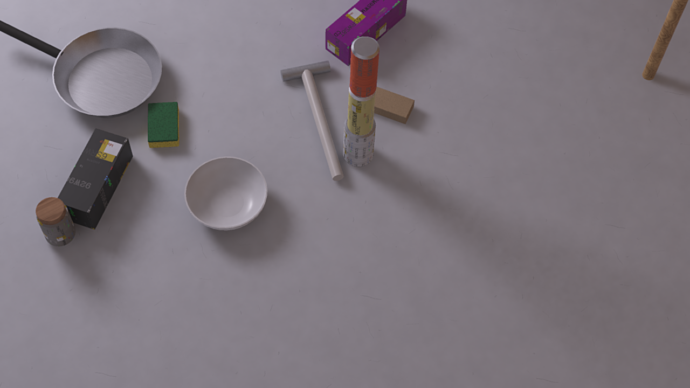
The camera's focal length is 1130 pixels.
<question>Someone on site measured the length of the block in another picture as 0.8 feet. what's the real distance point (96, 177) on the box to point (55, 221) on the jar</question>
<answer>About 0.5 feet</answer>
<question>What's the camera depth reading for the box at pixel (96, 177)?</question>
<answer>About 7.6 feet</answer>
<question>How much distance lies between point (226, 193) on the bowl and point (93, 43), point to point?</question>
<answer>About 1.6 feet</answer>
